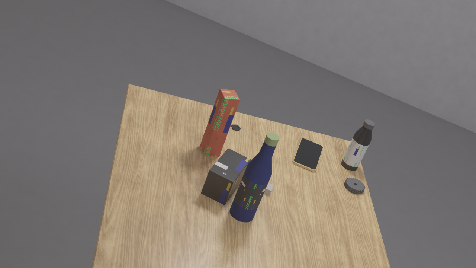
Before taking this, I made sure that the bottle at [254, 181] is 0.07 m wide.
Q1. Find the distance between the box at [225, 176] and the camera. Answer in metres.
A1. 2.1

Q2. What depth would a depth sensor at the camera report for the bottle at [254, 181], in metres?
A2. 2.02

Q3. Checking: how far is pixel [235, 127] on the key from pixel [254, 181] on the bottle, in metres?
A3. 0.5

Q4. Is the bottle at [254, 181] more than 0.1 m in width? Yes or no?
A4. no

